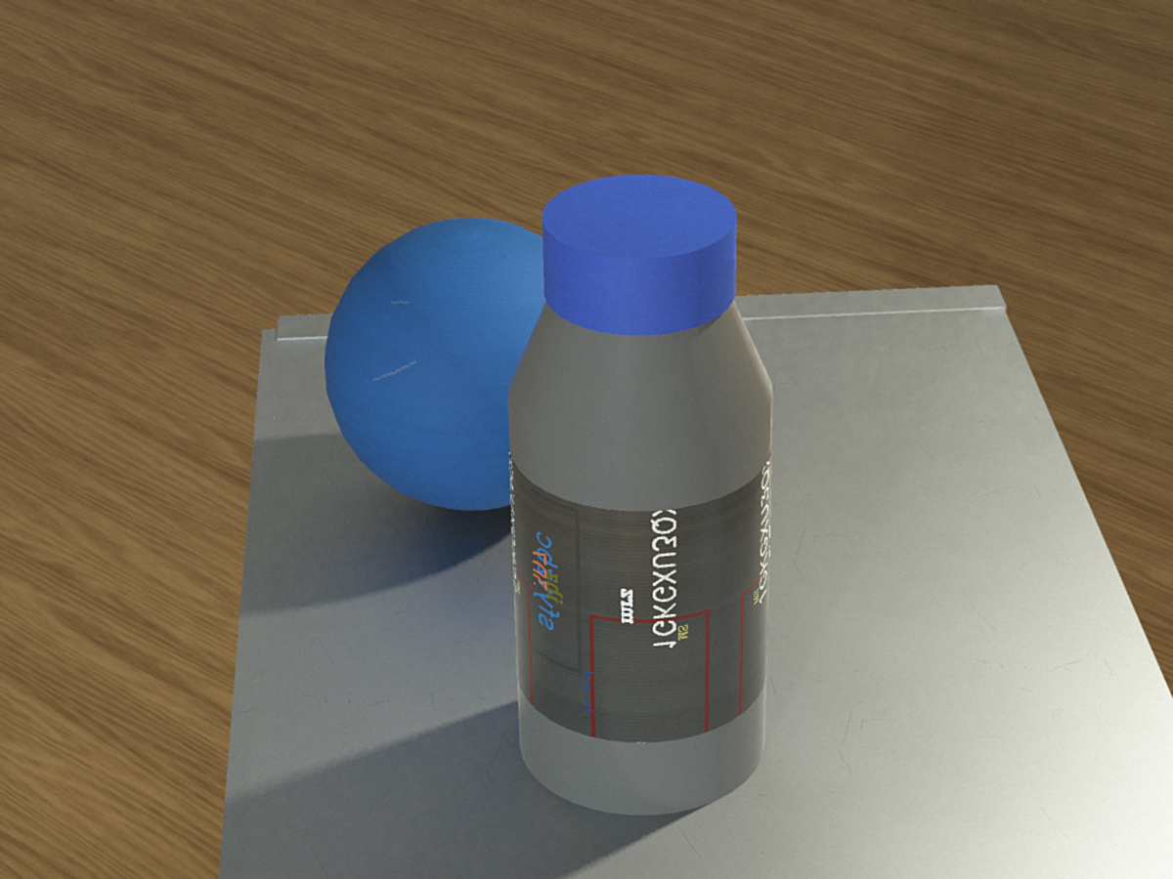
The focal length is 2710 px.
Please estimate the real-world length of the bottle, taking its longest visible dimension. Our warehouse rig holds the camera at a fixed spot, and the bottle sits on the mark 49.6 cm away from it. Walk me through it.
Depth = 49.6 cm (from the question)
Edges: (640, 175), (640, 815)
Span in pixels = 815 − 175 = 640 px
True span = depth × span in pixels ÷ focal length = 49.6 × 640 ÷ 2710 = 11.7 cm
